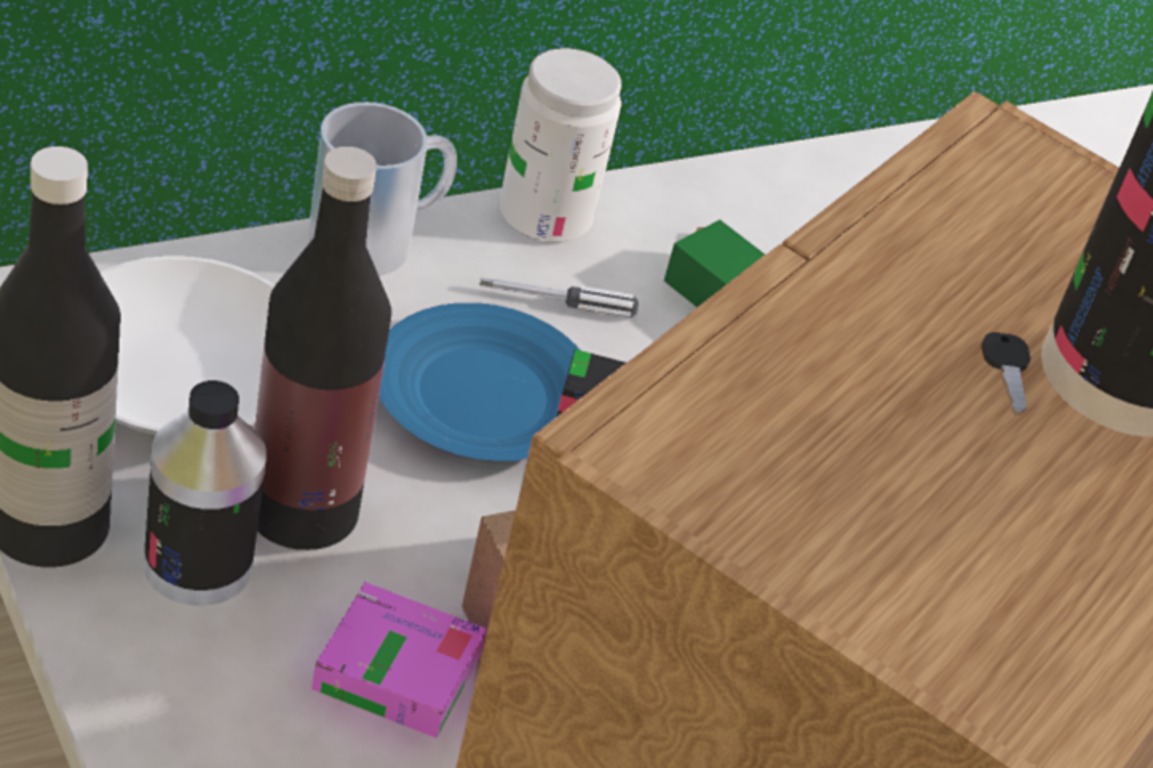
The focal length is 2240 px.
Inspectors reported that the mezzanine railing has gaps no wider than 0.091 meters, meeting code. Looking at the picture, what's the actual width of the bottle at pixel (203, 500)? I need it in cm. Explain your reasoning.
Depth ≈ 139.5 cm
Opposite edges: (150, 487), (261, 497)
Size in the image = √((261 − 150)² + (497 − 487)²) = 111 px
Real size = depth × size in the image / focal length = 139.5 × 111 / 2240 = 6.9 cm
